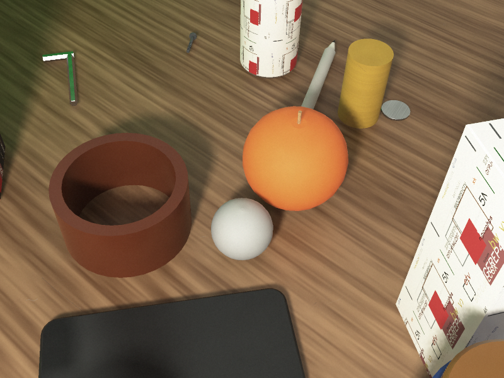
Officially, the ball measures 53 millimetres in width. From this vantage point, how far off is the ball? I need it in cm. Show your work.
True size = 5.3 cm (given)
Opposite edges: (211, 229), (272, 229)
Size in pixels = 272 − 211 = 61 px
Focal length ≈ 610 px
Distance from the camera = focal length × true size / size in pixels = 610 × 5.3 / 61 = 53.0 cm
